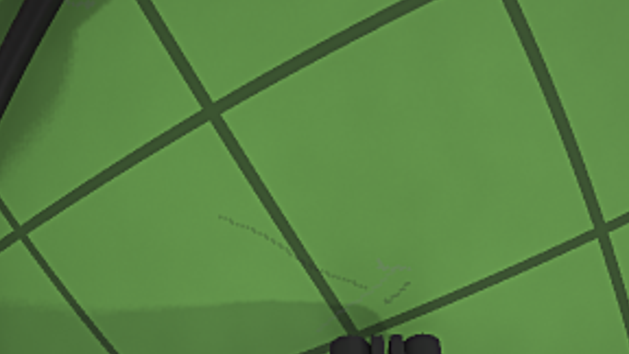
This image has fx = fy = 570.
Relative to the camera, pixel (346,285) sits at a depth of 4 in.
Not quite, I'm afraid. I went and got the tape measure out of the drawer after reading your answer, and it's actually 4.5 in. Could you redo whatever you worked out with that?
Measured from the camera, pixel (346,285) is 4.5 in away.
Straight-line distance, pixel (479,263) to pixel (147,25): 3.1 in.
